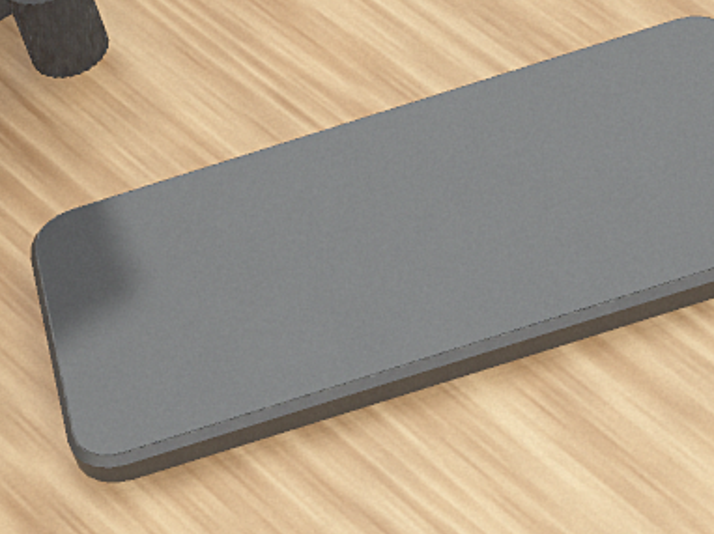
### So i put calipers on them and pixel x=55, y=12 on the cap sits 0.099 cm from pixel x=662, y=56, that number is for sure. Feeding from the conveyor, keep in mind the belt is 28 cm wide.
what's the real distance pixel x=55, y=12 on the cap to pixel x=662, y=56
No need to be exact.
That 0.099 cm doesn't fit this picture. I'd estimate 14 cm.

